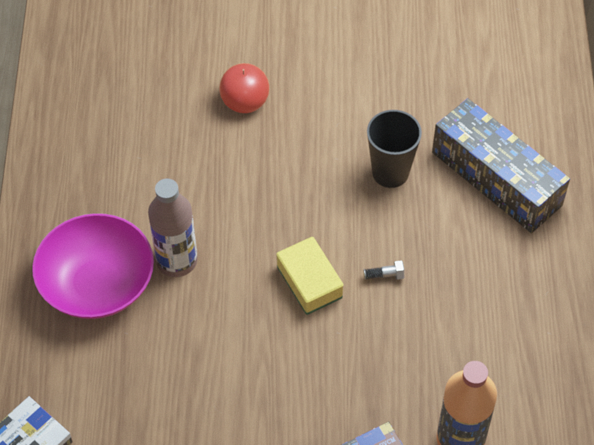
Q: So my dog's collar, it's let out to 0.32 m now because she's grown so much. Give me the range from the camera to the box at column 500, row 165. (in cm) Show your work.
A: True size ~ 21.0 cm
Edge pixels: (443, 118), (556, 210)
Size in pixels = sqrt((556 - 443)**2 + (210 - 118)**2) = 146 px
Focal length ~ 1470 px
Distance = focal length * true size / size in pixels = 1470 * 21.0 / 146 = 211.4 cm
